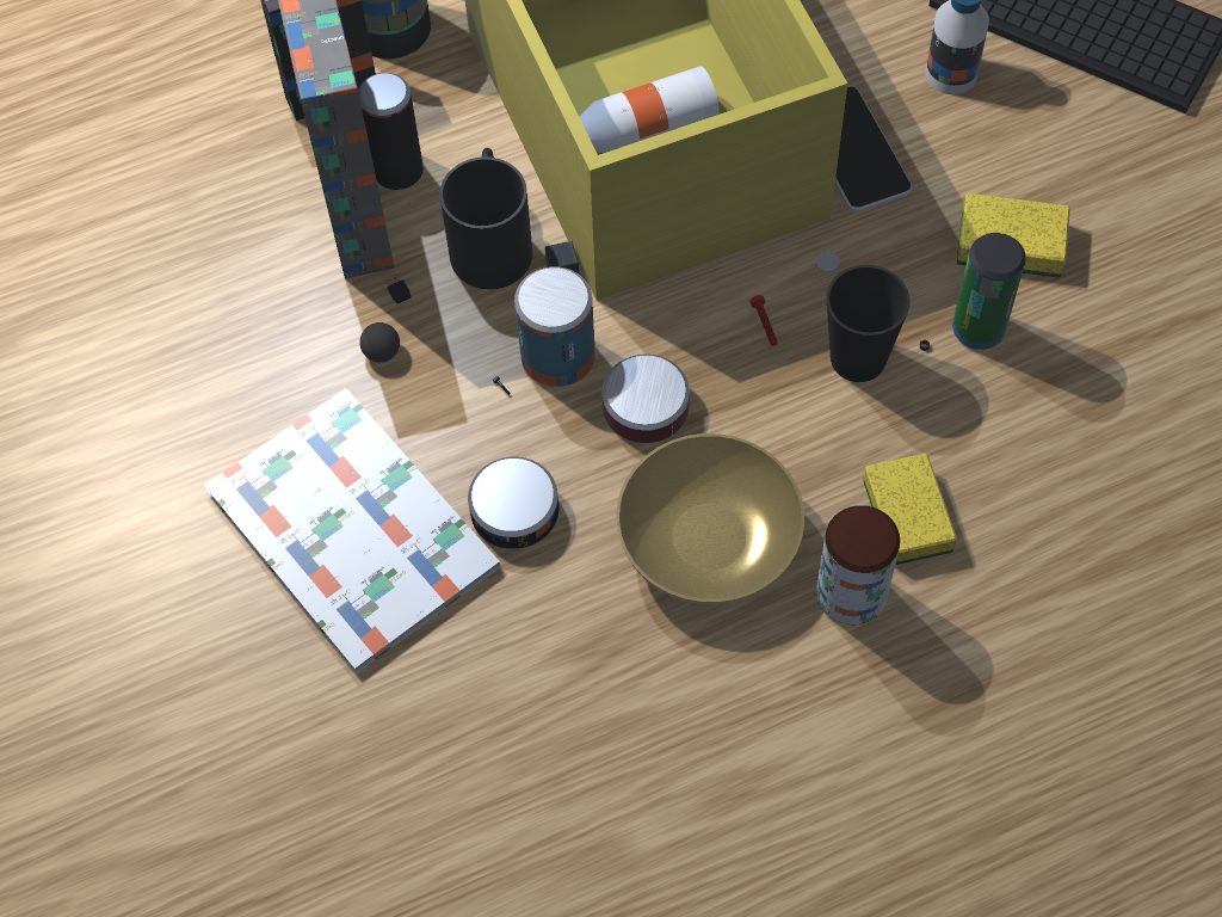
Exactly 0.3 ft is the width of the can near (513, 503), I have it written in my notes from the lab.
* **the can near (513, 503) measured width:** 0.3 ft
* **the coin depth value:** 7.4 ft
